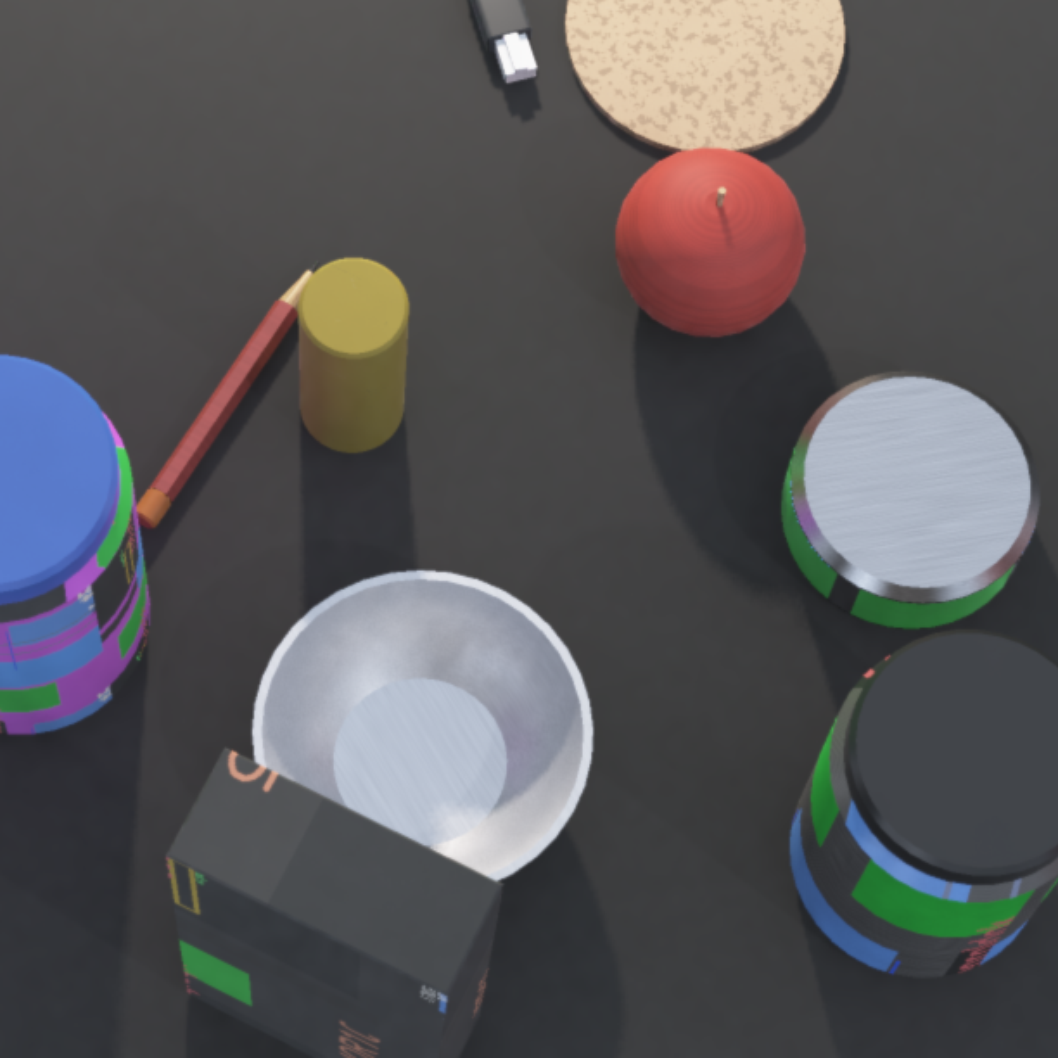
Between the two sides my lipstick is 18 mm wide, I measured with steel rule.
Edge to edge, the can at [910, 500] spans 83 mm.
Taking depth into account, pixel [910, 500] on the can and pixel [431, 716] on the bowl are 178 mm apart.
